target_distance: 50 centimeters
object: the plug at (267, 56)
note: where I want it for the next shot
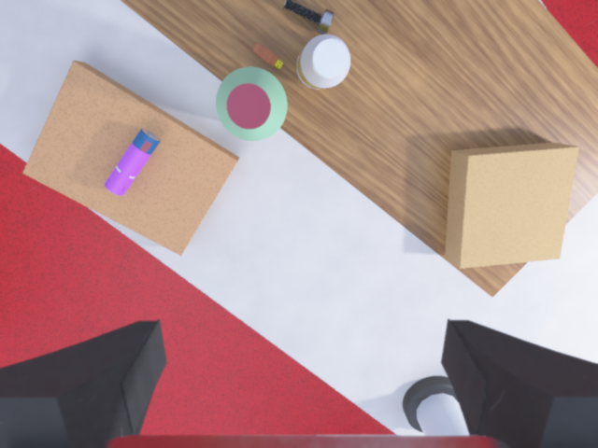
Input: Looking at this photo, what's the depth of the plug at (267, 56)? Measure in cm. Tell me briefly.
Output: 39.1 cm.
